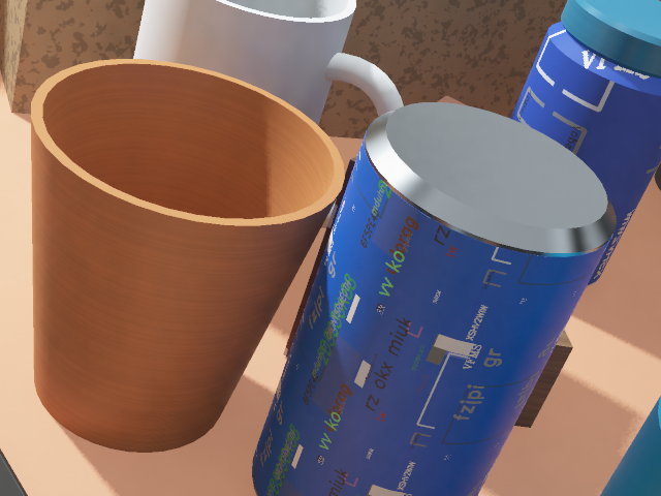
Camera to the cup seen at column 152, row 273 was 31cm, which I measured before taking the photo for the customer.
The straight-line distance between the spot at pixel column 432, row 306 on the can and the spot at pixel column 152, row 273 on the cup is 8.3cm.
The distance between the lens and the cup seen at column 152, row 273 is 31cm.
